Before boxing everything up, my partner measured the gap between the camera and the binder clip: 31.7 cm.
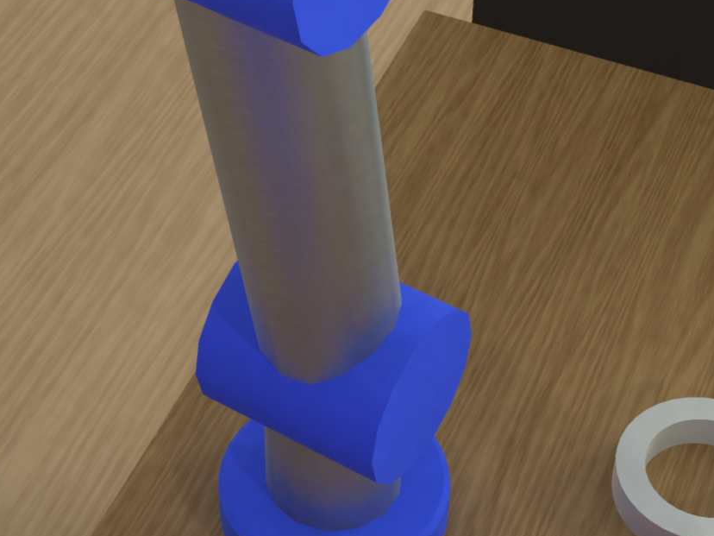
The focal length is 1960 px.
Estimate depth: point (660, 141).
143.8 cm
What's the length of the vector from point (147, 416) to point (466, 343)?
120.9 cm
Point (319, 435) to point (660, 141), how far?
48.5 cm
